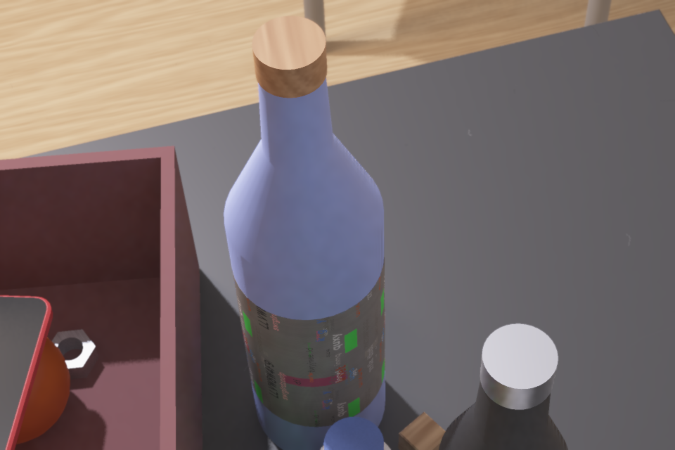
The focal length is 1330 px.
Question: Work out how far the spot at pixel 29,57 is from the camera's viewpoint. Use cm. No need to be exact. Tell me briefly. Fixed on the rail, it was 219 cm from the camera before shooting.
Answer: From what you told me, 219 cm.

